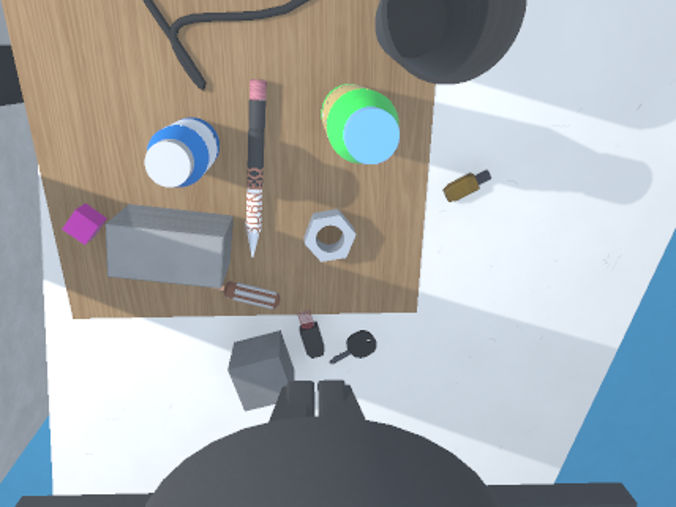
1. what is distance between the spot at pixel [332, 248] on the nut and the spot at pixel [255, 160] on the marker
It comes to 10 cm.
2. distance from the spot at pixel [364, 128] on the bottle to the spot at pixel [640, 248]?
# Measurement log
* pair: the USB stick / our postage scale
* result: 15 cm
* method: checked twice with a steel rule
I'd say 33.1 cm.
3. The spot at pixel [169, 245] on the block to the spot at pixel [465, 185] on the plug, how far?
That's roughly 24.6 cm.
